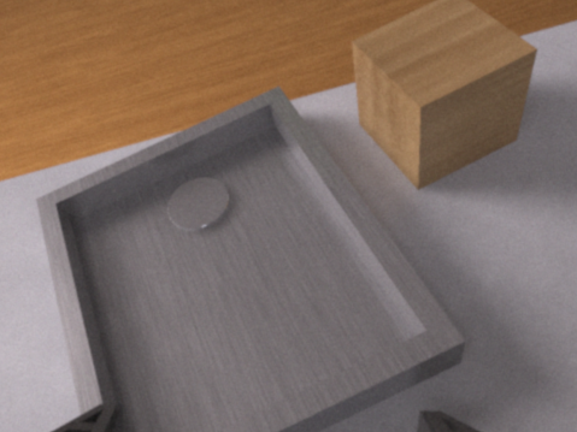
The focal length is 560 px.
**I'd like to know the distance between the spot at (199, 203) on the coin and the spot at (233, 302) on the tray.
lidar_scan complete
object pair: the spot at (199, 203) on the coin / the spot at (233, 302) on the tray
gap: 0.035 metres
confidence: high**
0.035 metres.

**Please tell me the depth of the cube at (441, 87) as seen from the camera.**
0.139 metres.

